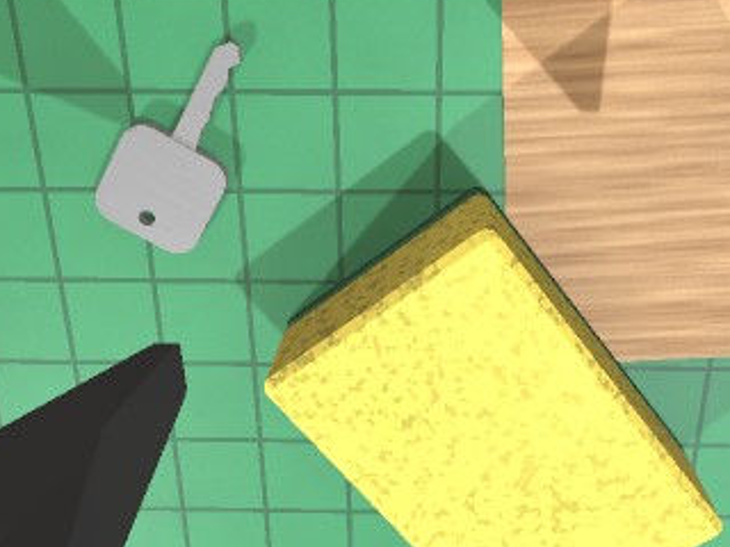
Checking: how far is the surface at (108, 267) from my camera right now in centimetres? 19.6 cm.
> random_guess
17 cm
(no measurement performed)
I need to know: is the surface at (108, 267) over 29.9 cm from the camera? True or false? False.
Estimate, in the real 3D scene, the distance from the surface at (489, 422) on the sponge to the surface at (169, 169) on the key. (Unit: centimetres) 9.5 cm.
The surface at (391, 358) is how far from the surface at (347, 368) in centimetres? 1 cm.
